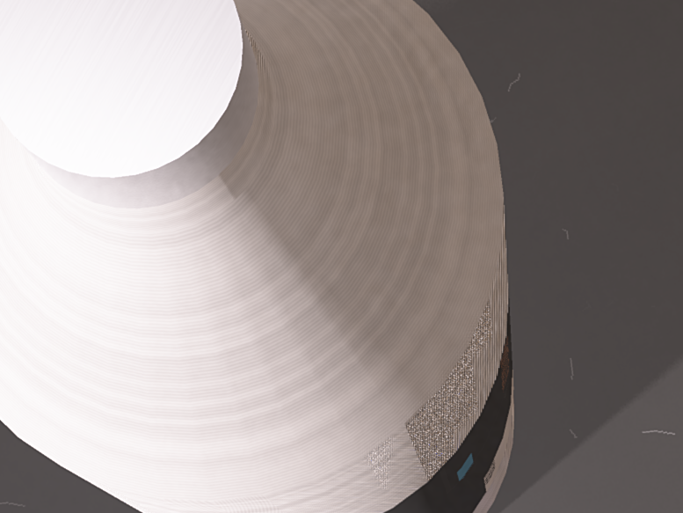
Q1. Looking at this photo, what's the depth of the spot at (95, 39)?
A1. 26.4 cm.

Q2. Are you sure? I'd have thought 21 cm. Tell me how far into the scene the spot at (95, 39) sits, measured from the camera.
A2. 26.4 cm.

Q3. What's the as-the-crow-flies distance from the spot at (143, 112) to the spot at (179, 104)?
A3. 0.4 cm.

